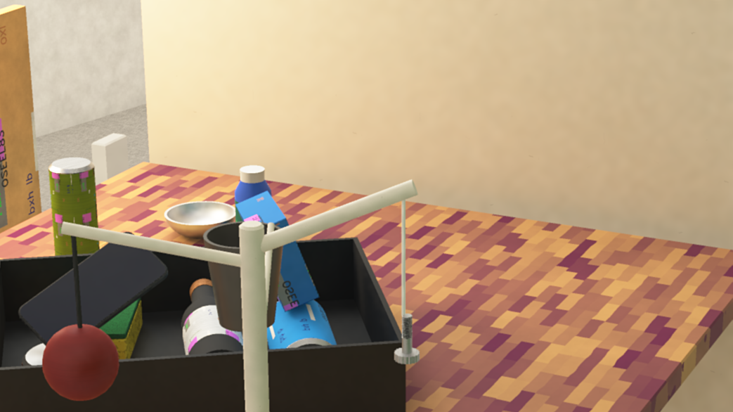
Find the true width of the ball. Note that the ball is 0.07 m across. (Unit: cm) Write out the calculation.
Real span = 7.0 cm, as given
No estimate is needed, so the answer is 7.0 cm.
